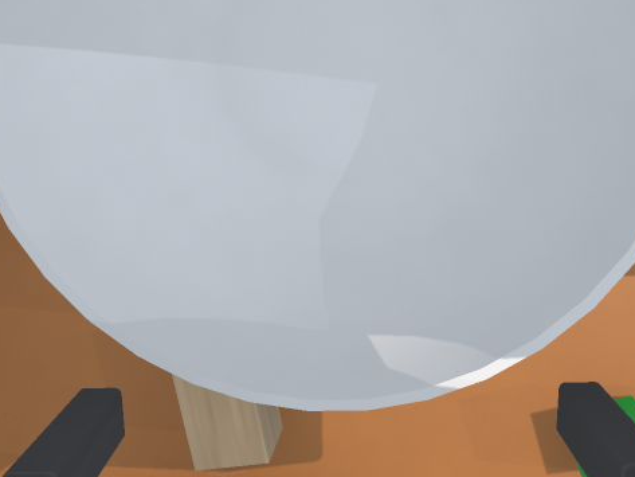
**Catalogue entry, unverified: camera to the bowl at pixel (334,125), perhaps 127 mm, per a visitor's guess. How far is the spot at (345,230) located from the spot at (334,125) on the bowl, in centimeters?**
3.1 centimeters.

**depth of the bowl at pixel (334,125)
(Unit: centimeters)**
18.4 centimeters.

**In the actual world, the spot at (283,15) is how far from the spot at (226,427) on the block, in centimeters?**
12.3 centimeters.

